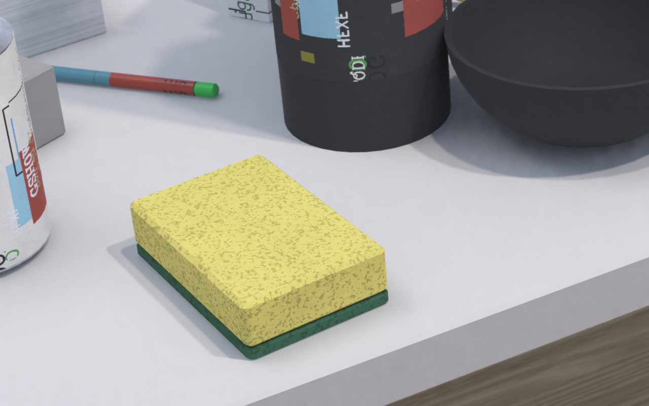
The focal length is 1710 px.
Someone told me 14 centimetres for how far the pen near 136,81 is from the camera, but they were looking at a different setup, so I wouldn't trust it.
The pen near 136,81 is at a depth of 94 centimetres.
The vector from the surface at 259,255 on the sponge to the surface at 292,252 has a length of 1.4 centimetres.
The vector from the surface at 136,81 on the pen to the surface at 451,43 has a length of 19.3 centimetres.
